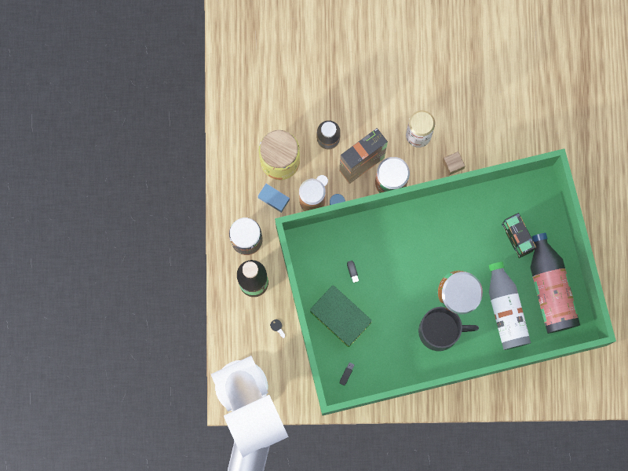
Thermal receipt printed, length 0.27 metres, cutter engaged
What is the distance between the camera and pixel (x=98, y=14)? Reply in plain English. About 4.84 metres from the camera.
